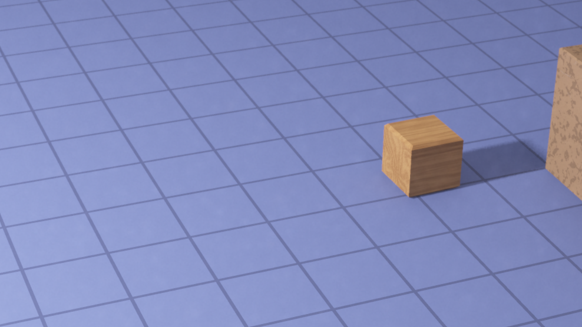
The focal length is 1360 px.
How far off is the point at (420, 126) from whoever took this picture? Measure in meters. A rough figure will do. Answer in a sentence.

The point at (420, 126) is at a depth of 0.64 m.

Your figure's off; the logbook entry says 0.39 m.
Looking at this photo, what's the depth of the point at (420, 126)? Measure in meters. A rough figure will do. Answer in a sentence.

The point at (420, 126) sits 0.39 m from the camera.

